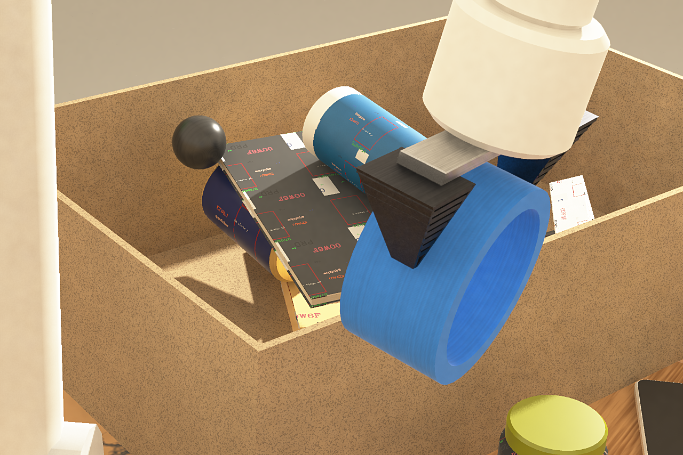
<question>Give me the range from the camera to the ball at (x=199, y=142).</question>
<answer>1147 mm</answer>
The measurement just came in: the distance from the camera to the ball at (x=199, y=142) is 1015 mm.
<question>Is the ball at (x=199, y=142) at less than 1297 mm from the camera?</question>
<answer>yes</answer>
